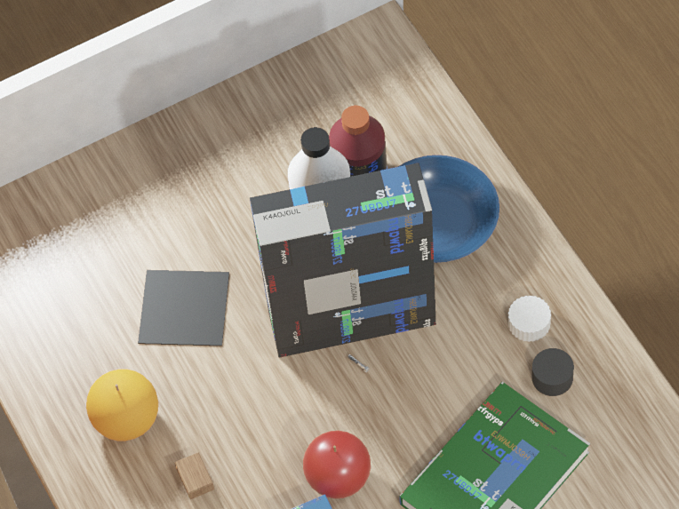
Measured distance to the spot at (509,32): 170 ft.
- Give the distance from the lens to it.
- It looks closer to 12.1 ft, so I'd double-check that 170 ft.
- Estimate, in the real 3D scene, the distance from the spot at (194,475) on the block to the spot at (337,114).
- 1.6 ft
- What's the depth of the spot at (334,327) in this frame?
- 8 ft
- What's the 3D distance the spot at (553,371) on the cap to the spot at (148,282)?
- 1.5 ft
